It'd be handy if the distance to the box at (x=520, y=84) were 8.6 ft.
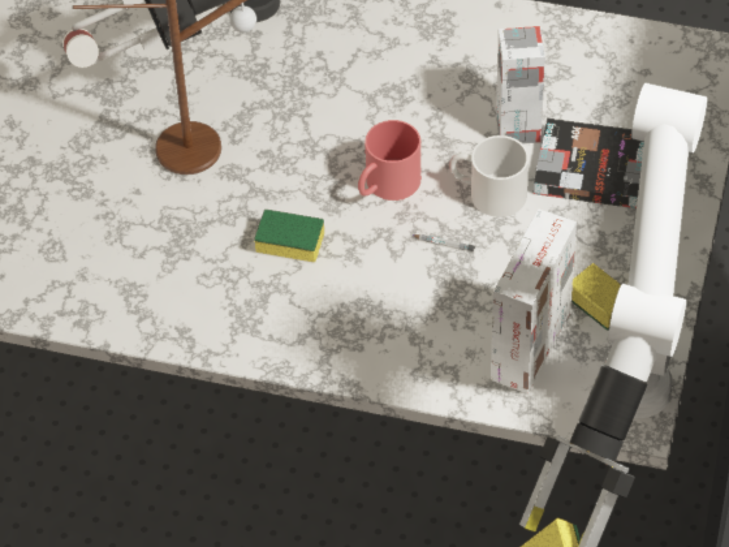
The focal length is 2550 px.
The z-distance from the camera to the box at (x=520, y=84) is 12.7 ft.
